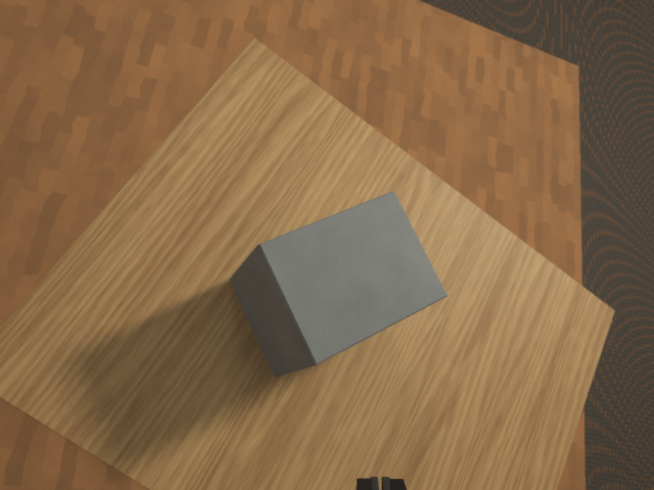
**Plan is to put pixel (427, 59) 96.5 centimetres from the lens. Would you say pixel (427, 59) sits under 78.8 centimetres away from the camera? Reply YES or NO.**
YES

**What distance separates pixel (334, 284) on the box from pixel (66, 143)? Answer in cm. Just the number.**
19.9

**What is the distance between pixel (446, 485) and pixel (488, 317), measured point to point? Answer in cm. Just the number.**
12.6

